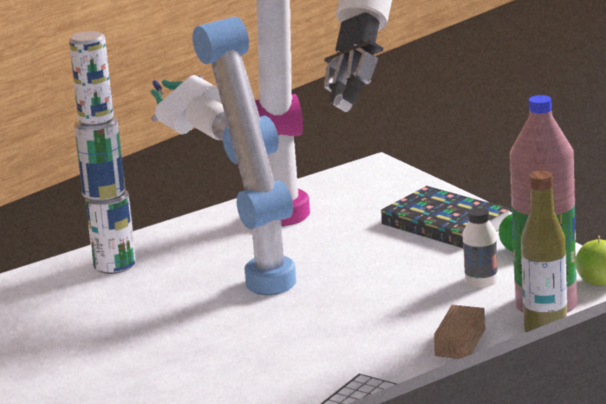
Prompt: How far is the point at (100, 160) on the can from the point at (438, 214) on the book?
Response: 0.54 m

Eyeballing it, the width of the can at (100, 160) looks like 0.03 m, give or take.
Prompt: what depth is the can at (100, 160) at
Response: 2.74 m

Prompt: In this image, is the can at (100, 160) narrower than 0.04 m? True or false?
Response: false

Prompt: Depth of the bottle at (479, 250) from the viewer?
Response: 2.65 m

